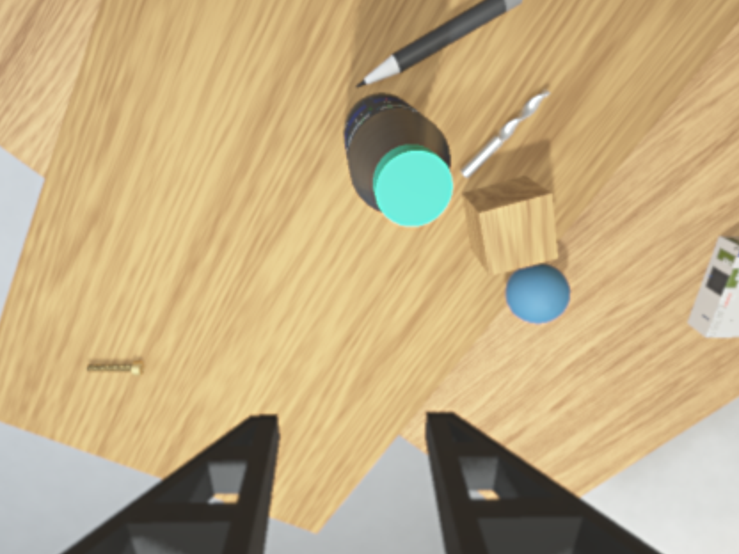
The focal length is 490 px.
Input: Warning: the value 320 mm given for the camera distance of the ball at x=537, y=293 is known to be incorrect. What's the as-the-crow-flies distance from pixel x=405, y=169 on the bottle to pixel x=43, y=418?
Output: ~380 mm
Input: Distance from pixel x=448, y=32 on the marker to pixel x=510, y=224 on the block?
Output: Looks like 115 mm.
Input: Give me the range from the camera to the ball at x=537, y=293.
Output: Depth: 328 mm.
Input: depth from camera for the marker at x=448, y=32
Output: That's 281 mm.
